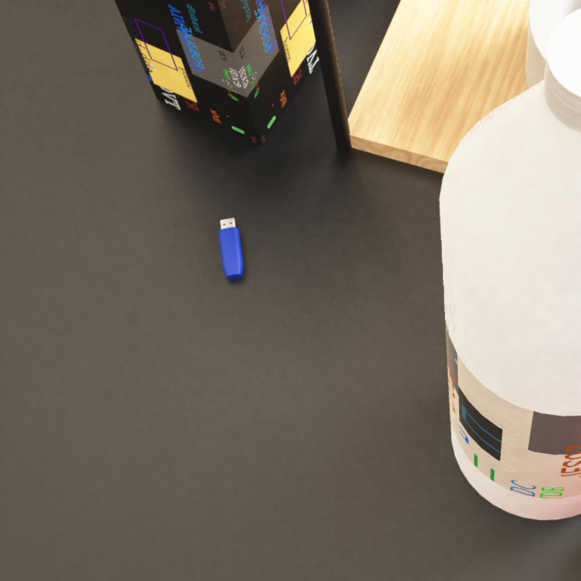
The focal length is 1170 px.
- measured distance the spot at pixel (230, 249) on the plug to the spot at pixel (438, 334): 12.1 cm
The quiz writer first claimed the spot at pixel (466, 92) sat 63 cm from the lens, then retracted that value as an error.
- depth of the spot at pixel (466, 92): 64.6 cm
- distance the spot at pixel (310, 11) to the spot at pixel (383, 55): 12.5 cm
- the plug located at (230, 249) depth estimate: 63.1 cm
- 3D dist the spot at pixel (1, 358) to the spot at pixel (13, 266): 5.6 cm
